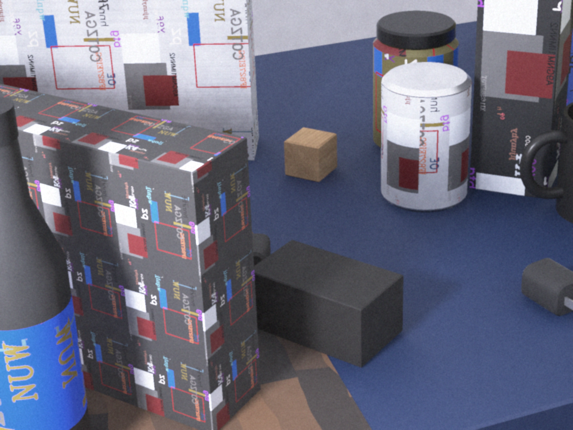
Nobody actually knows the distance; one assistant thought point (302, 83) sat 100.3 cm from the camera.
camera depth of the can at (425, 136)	91.9 cm
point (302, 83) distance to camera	123.4 cm
